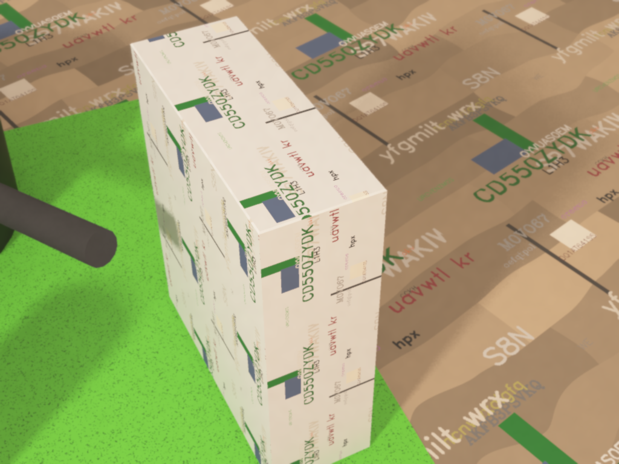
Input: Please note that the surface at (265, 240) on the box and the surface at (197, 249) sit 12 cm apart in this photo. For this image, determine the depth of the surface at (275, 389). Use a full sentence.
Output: Relative to the camera, the surface at (275, 389) sits at a depth of 47 cm.
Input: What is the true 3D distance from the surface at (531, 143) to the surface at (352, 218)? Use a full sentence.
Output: In the real scene, the surface at (531, 143) and the surface at (352, 218) are separated by 38.1 cm, point to point.
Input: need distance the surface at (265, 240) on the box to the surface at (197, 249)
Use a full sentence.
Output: Taking depth into account, the surface at (265, 240) on the box and the surface at (197, 249) are 12 cm apart.
